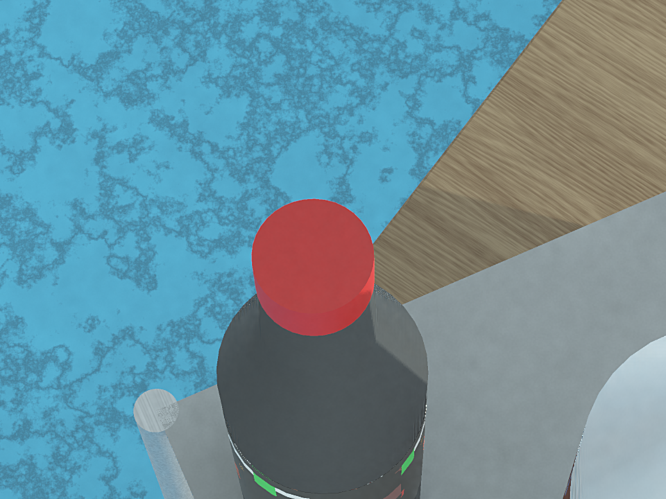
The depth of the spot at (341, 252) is 54.5 centimeters.
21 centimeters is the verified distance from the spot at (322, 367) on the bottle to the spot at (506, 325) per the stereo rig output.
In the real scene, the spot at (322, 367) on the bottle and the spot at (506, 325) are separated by 21 centimeters, point to point.
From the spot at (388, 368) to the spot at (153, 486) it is 173 centimeters.
